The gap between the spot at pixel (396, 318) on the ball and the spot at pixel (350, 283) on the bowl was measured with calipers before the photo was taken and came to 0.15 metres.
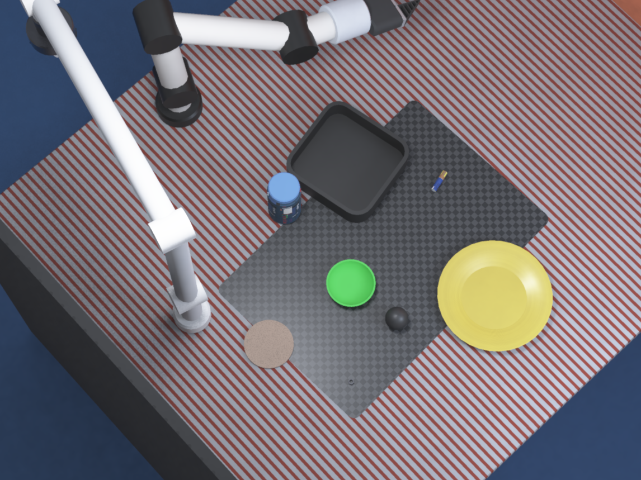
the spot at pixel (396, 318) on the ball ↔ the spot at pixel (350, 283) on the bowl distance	0.15 metres
